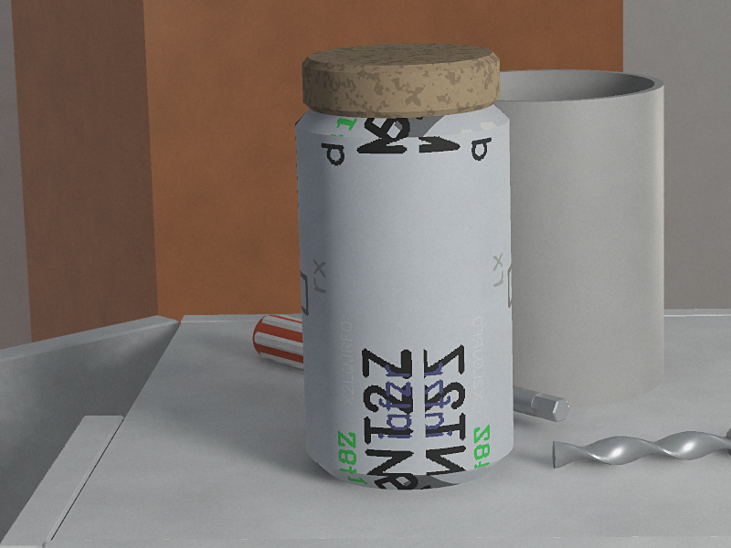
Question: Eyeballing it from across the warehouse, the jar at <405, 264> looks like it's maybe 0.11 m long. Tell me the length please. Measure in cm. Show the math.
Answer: Distance from the camera ≈ 66.2 cm
Opposite edges: (399, 44), (412, 489)
Apparent span = √((412 - 399)² + (489 - 44)²) = 445 px
Focal length ≈ 2230 px
True span = distance from the camera × apparent span / focal length = 66.2 × 445 / 2230 = 13.2 cm
